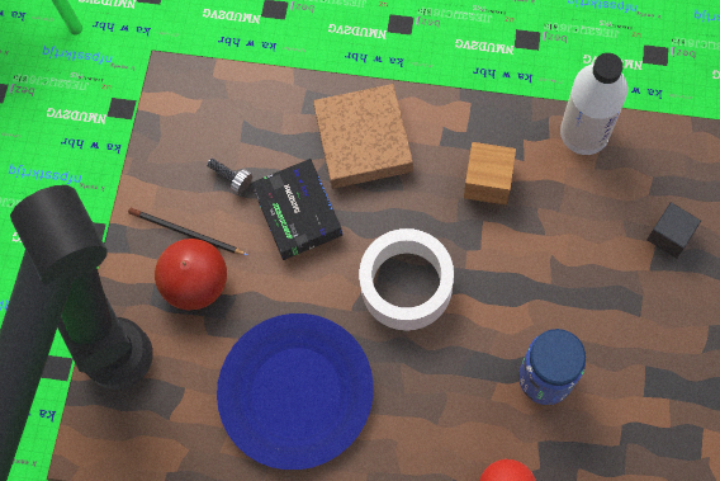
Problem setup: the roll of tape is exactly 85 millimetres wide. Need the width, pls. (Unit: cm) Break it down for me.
True size = 8.5 cm (your figure)
Answer: 8.5 cm
